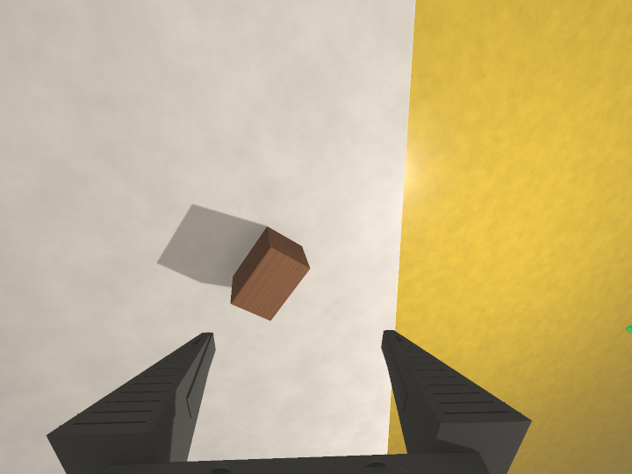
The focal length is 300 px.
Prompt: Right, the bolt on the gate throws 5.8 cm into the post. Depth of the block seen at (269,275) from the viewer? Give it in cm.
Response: 35.3 cm

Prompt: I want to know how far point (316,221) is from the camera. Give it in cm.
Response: 40.8 cm

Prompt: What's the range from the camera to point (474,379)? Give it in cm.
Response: 190.3 cm

